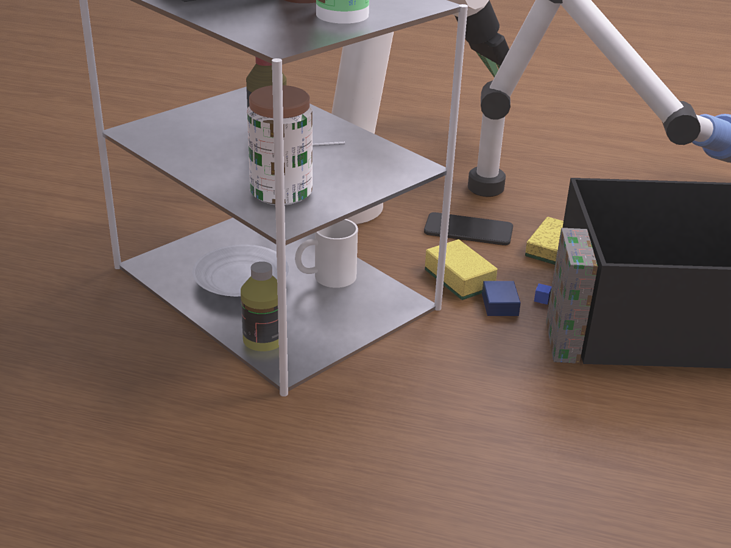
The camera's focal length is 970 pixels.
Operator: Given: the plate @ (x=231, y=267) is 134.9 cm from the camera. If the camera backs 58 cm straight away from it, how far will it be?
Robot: 192.9 cm
